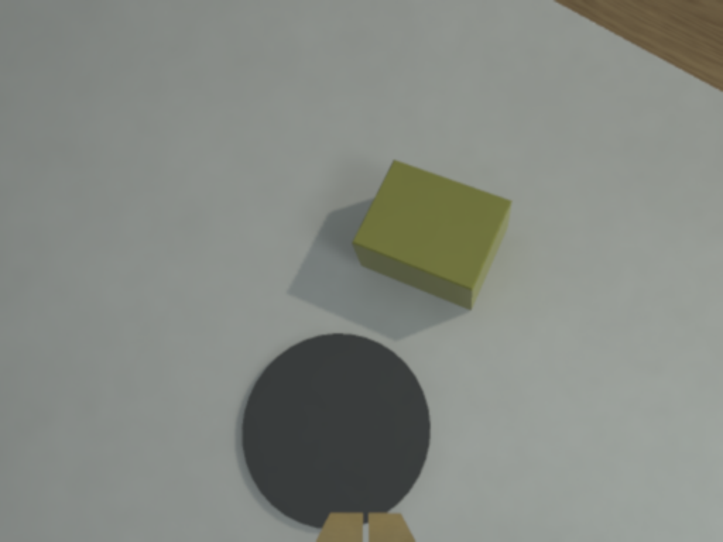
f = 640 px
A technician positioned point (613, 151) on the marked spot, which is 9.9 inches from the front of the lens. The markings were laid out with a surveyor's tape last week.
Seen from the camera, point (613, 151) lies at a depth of 9.9 inches.
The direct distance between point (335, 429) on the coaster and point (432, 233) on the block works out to 3.1 inches.
